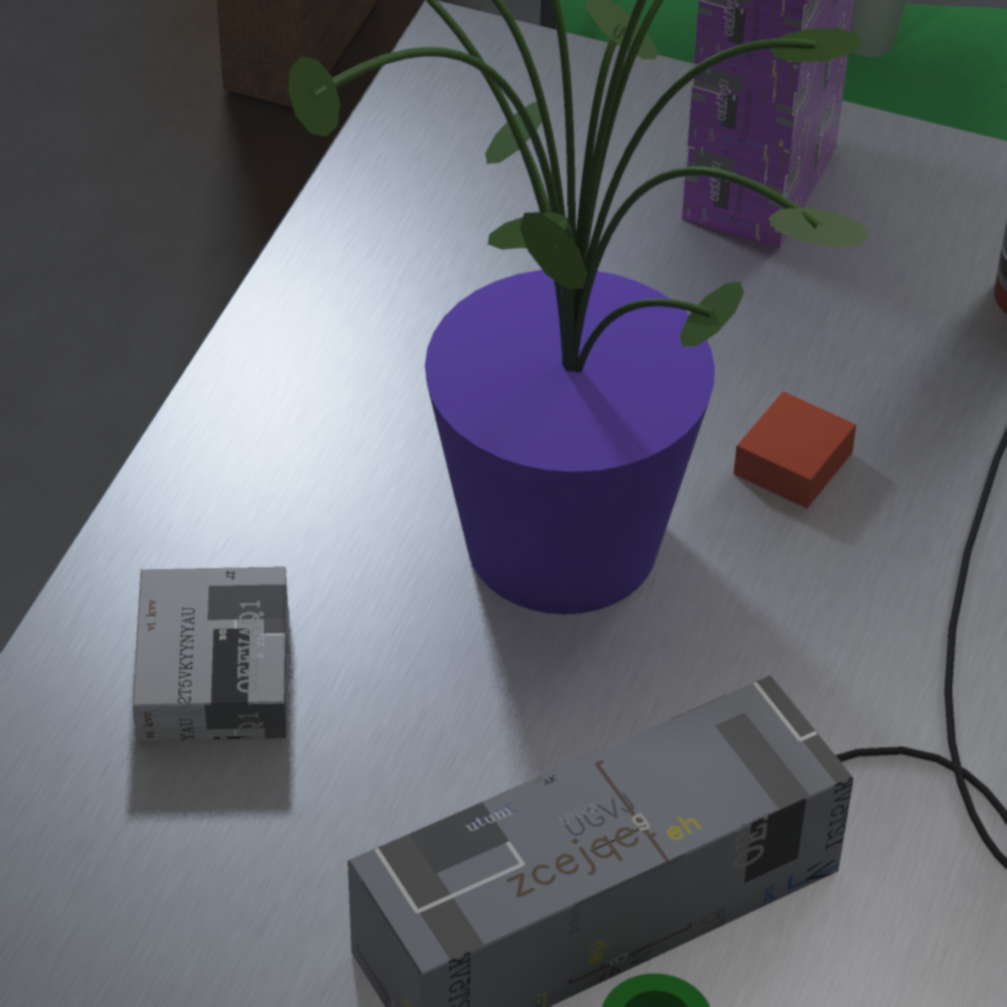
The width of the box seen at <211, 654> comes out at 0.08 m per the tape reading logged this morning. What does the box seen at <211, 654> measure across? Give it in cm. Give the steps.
Real size = 8.0 cm (given)
So the width is 8.0 cm.
